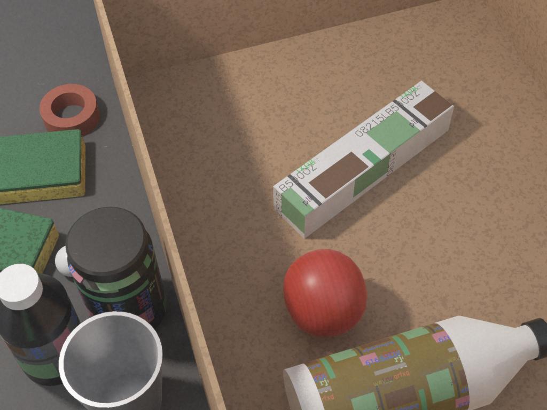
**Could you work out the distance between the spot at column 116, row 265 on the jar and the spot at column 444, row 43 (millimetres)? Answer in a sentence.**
Between the spot at column 116, row 265 on the jar and the spot at column 444, row 43, the distance is 443 millimetres.

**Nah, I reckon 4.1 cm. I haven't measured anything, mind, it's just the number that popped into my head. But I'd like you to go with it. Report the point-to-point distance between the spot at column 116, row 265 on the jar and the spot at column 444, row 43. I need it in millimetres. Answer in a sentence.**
The segment joining the spot at column 116, row 265 on the jar and the spot at column 444, row 43 has a length of 443 millimetres.

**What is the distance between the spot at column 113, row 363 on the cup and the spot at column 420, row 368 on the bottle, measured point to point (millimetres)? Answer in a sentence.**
The Euclidean distance from the spot at column 113, row 363 on the cup to the spot at column 420, row 368 on the bottle measures 236 millimetres.

